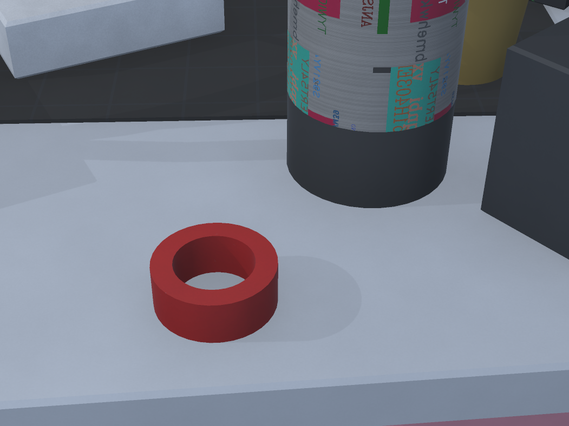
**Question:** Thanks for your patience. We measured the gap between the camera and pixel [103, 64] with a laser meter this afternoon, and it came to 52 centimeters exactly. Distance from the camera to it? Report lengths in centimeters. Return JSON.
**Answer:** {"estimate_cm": 52}

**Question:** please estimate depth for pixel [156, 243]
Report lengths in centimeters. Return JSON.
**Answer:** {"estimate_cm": 39.9}

